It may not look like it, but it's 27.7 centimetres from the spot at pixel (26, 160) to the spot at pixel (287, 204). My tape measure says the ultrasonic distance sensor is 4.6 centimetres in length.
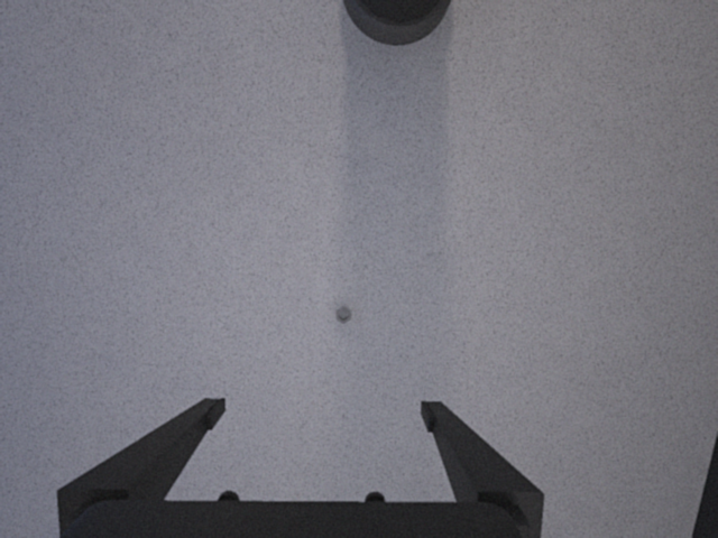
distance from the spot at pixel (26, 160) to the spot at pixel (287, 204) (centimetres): 27.7
